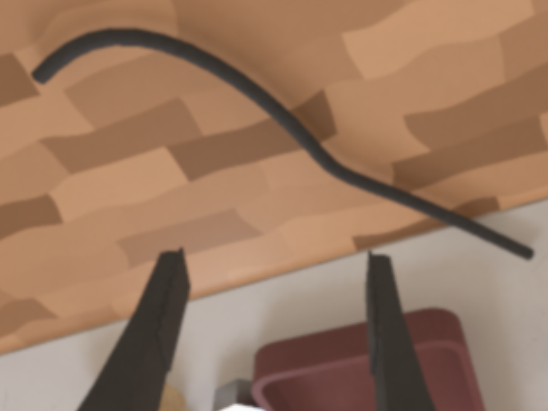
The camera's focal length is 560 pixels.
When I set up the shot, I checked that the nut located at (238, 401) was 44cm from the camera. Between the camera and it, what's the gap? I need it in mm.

440

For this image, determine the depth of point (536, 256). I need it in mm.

355

